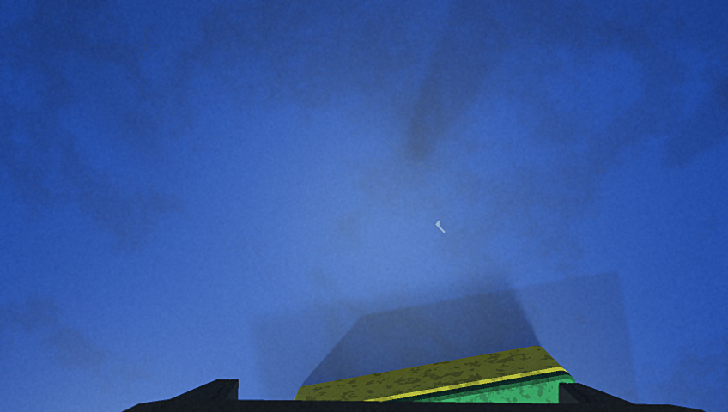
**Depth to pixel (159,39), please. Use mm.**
About 201 mm.

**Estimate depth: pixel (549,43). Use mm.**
It's about 199 mm away.

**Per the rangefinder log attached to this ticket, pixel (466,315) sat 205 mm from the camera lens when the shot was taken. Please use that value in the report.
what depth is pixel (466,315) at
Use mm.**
The camera is 205 mm from pixel (466,315).

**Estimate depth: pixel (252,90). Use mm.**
201 mm.

